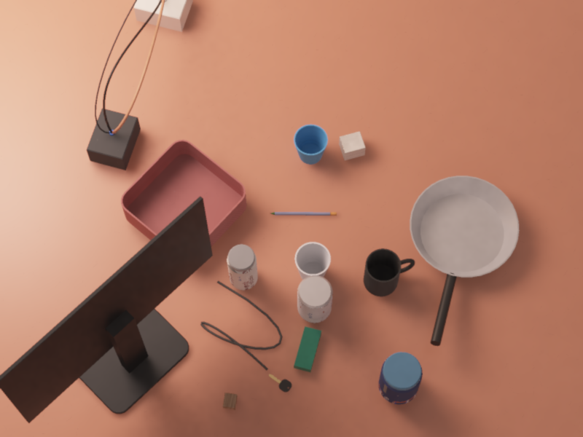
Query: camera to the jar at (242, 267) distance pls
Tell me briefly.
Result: About 2.84 m.
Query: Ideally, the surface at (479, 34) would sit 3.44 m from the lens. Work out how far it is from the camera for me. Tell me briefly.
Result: It's roughly 3.2 m from the lens.
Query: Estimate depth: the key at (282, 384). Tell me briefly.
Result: Looks like 2.88 m.
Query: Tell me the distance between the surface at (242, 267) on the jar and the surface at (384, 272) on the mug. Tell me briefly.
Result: Roughly 0.34 m in a straight line.
